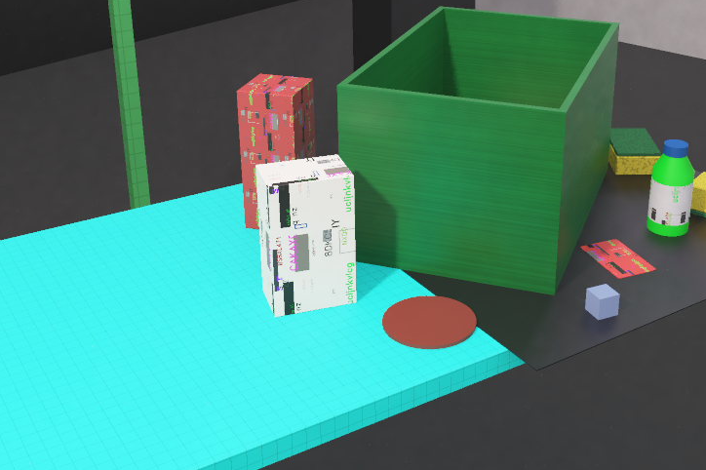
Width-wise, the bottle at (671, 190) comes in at 5cm.
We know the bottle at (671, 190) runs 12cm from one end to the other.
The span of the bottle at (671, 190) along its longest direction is 12cm.
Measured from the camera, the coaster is 106cm away.
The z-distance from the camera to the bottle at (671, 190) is 124cm.
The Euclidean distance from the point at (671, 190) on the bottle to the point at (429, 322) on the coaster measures 36cm.
